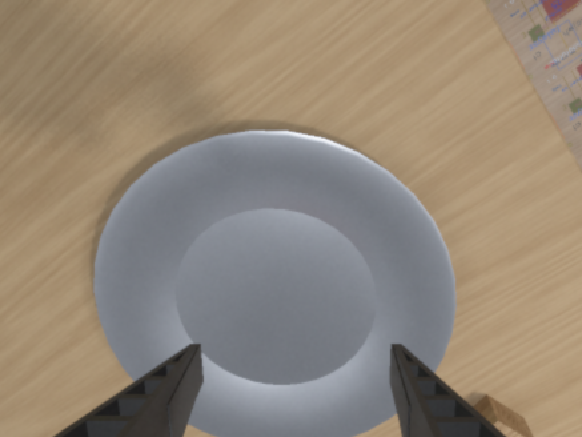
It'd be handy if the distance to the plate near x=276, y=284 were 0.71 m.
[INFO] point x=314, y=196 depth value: 0.32 m
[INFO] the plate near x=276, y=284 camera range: 0.35 m
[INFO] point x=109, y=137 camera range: 0.33 m
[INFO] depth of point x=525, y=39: 1.09 m
